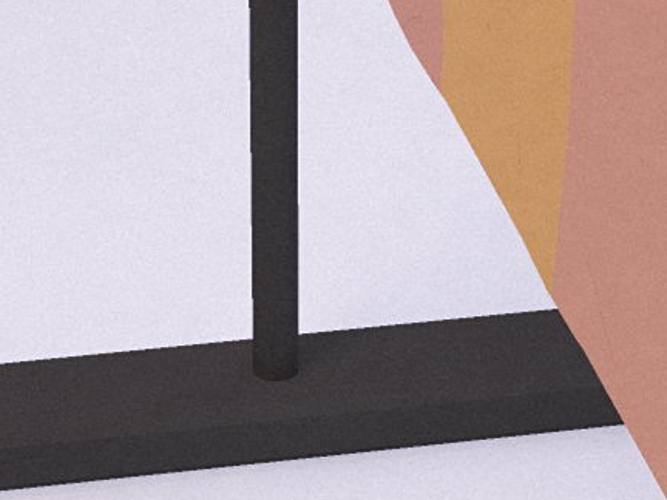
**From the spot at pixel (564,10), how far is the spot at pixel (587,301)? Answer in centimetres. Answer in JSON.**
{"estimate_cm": 3.2}

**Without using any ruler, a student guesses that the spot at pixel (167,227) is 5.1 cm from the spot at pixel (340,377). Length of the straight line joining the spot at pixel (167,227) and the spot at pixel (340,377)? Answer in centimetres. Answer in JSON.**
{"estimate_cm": 9.3}

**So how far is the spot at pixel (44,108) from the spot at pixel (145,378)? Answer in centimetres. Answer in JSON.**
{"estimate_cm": 14.9}

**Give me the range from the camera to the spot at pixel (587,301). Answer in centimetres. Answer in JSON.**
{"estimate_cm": 37.9}

